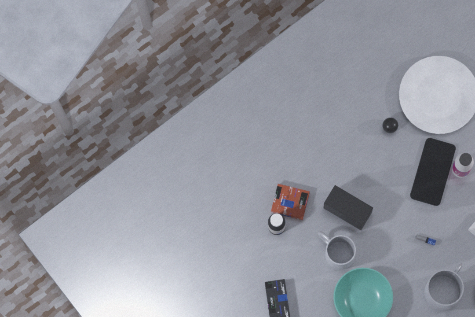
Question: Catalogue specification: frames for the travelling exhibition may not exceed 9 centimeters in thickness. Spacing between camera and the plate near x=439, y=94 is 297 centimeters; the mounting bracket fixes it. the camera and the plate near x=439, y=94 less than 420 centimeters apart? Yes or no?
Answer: yes

